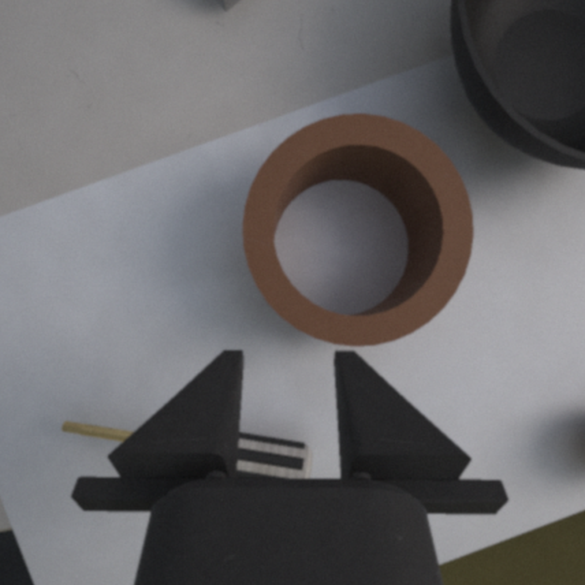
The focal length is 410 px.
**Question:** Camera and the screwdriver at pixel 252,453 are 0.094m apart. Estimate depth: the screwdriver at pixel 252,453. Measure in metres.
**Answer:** According to the information above, 0.094m.

